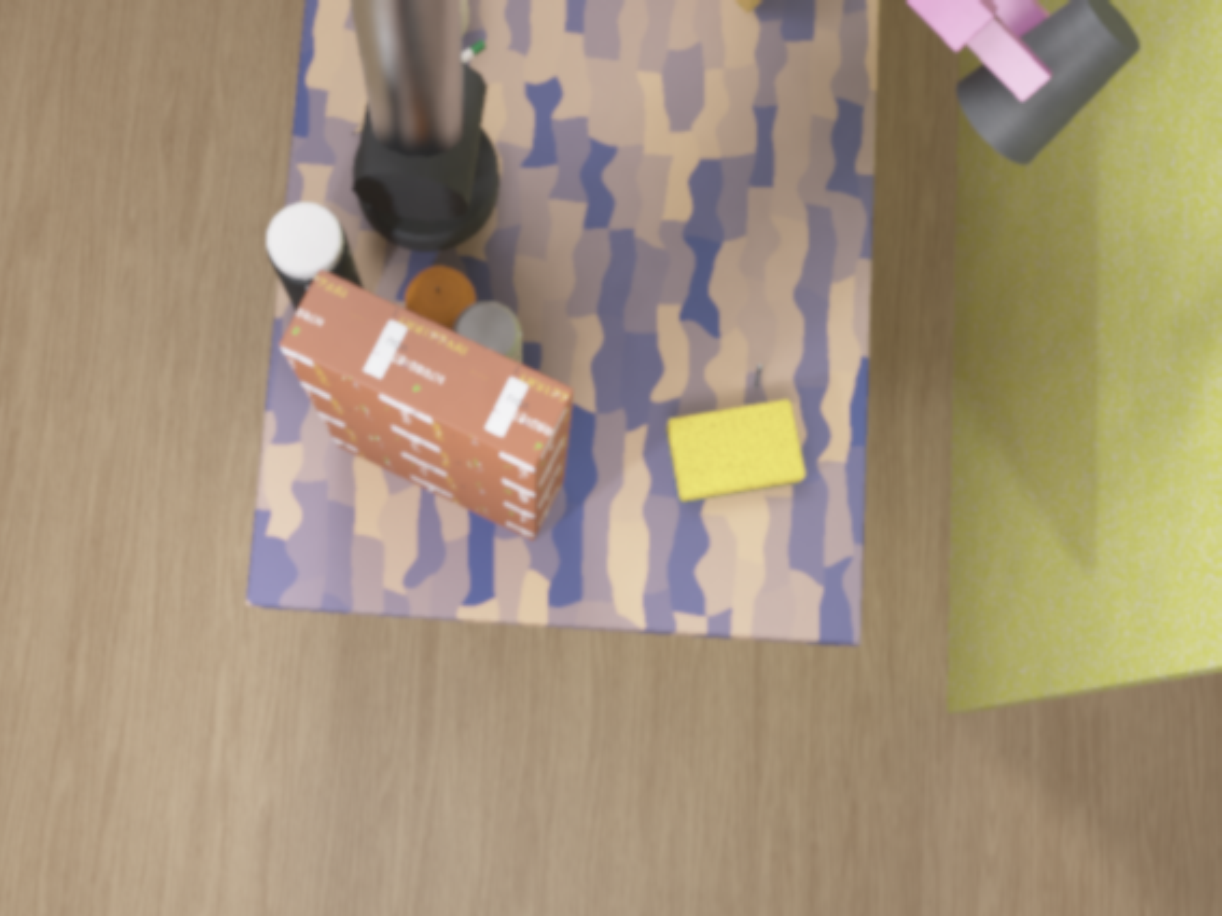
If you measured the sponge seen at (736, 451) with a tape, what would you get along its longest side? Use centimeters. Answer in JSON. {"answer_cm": 10.6}
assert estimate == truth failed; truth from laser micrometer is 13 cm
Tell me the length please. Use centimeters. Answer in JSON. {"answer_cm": 13}
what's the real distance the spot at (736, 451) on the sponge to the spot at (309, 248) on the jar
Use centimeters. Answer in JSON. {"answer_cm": 47.2}
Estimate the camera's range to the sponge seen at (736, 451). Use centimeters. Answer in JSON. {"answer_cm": 154.9}
